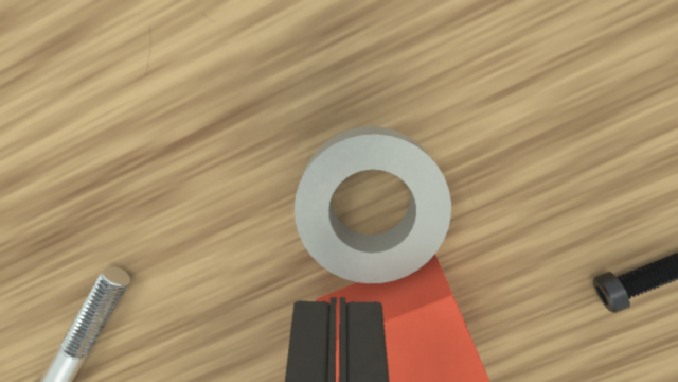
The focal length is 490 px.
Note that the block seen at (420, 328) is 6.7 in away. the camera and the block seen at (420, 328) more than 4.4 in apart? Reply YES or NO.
YES

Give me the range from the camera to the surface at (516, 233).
7.9 in

